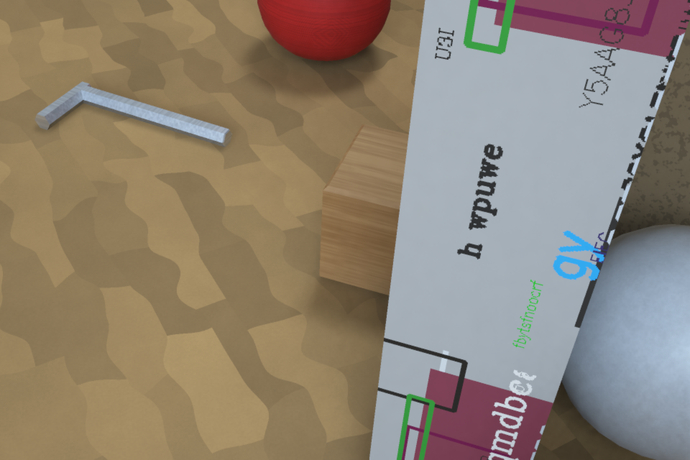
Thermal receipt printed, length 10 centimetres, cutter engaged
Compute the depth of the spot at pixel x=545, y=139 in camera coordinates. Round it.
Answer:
13 centimetres
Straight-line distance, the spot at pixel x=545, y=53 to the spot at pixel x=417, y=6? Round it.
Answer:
35 centimetres
